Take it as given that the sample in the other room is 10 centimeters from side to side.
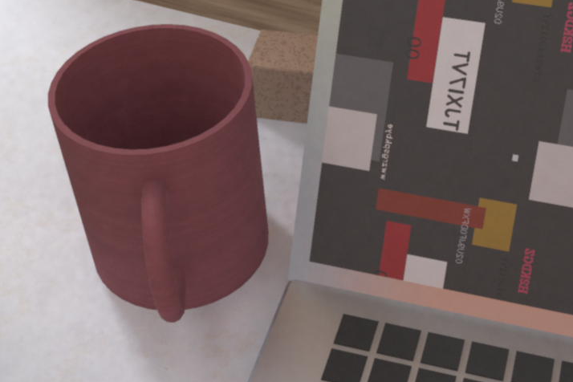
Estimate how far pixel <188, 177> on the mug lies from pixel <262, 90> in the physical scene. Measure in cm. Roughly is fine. 14 centimeters.
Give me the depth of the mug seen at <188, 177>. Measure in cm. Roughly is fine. 41 centimeters.
